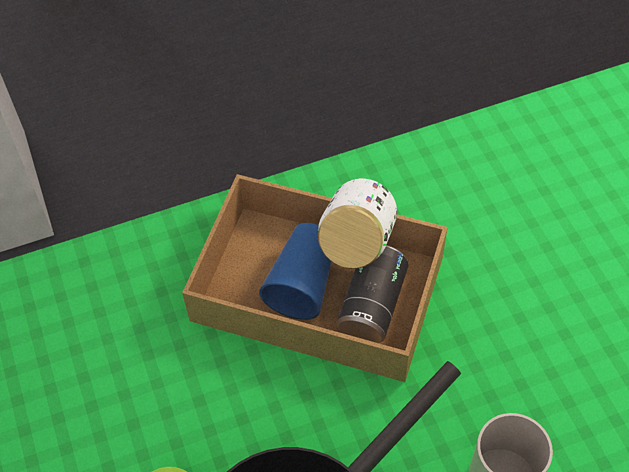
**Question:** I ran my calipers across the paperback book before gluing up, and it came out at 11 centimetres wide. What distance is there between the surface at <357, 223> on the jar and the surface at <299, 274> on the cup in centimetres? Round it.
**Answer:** 11 centimetres

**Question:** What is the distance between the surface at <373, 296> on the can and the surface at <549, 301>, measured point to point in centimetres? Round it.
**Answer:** 25 centimetres

